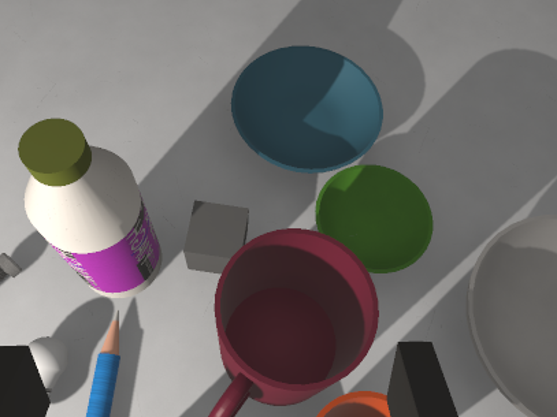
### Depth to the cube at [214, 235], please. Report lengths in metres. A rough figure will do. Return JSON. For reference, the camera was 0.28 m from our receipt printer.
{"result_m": 0.36}

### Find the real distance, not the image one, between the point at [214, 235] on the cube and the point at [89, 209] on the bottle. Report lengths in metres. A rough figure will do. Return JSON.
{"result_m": 0.11}

